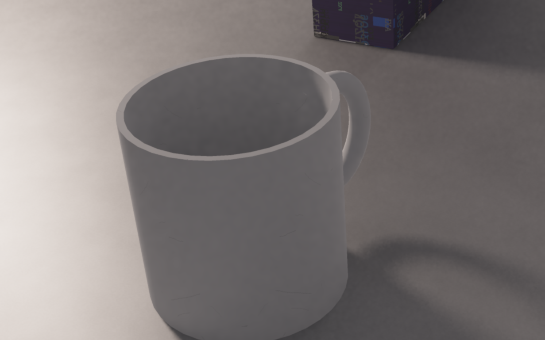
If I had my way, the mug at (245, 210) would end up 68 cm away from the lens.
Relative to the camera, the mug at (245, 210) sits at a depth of 33 cm.
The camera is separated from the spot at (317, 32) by 61 cm.
